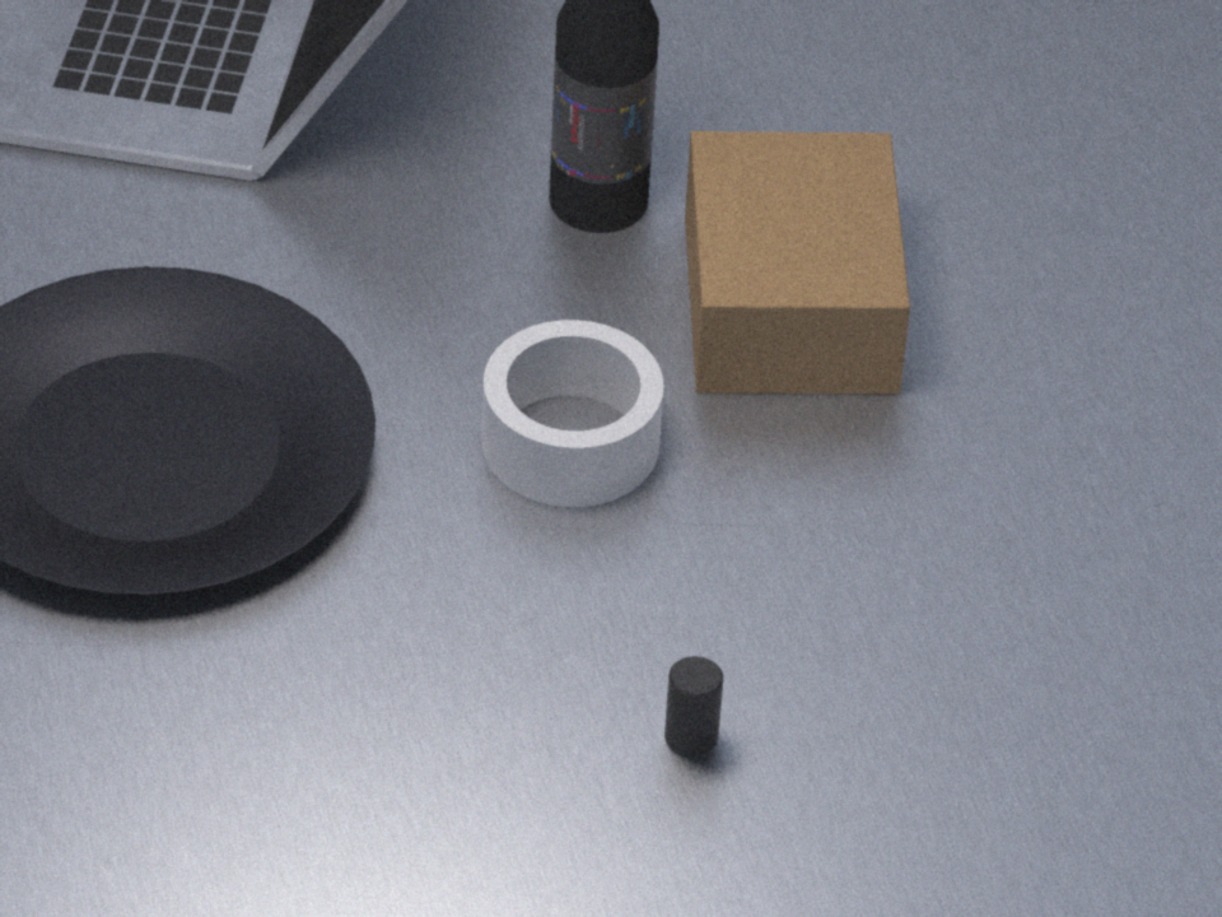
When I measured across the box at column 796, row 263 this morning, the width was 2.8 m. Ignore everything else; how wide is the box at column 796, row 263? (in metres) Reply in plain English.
It looks closer to 0.13 m, so I'd double-check that 2.8 m.

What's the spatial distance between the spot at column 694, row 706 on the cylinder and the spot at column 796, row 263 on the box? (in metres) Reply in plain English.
About 0.32 m apart.

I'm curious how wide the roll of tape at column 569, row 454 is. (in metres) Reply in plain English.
It measures about 0.1 m.

